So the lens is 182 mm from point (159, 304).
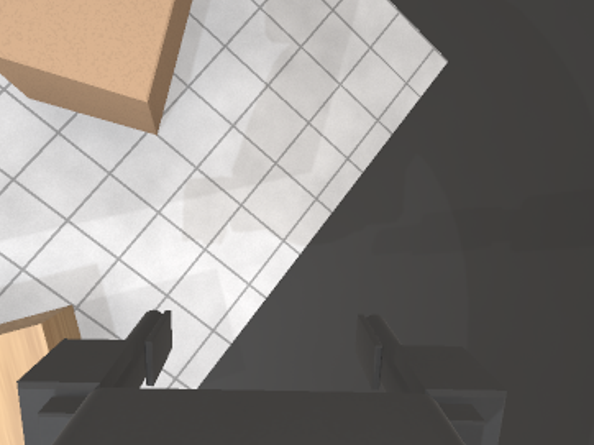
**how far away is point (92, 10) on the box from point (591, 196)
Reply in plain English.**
Straight line: 314 mm.

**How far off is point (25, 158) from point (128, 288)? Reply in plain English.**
79 mm

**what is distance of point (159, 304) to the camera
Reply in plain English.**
It's 182 mm, as stated.

